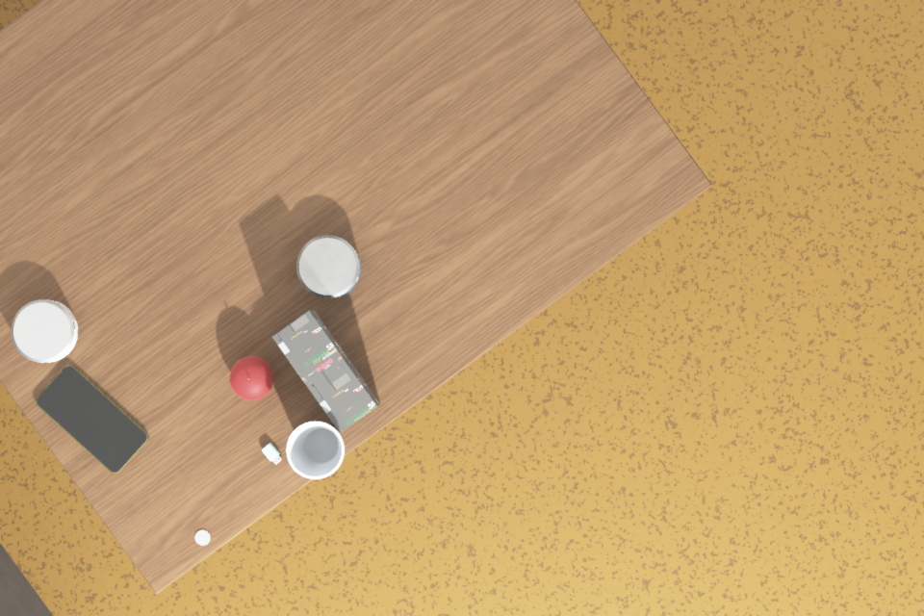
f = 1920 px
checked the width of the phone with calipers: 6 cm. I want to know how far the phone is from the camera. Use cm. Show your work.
Physical span ~ 6.0 cm, as given
Opposite edges: (74, 438), (110, 399)
Span in the image = sqrt((110 - 74)**2 + (438 - 399)**2) = 53 px
Distance = focal length * physical span / span in the image = 1920 * 6.0 / 53 = 217.4 cm
